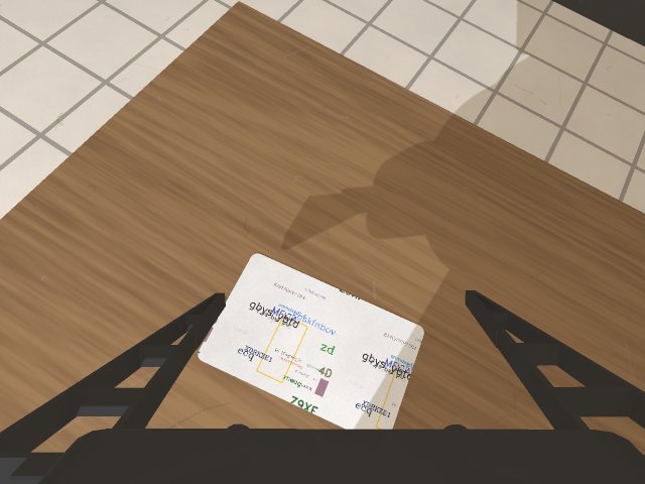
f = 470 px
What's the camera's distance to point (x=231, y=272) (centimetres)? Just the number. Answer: 21.6
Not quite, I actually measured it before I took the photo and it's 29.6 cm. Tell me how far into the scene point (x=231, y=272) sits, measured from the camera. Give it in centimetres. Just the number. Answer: 29.6
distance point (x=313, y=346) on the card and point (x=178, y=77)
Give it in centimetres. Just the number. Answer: 22.7
